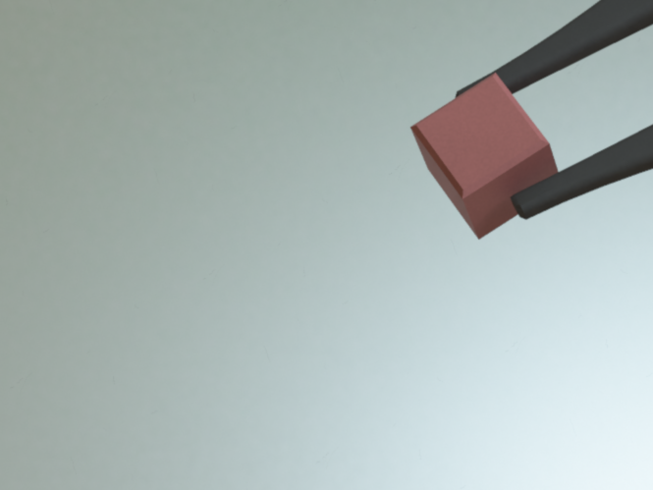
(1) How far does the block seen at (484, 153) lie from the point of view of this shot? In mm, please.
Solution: 524 millimetres
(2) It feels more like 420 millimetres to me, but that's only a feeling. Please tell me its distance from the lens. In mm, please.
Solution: 524 millimetres
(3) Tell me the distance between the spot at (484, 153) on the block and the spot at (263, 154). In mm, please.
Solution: 1122 millimetres
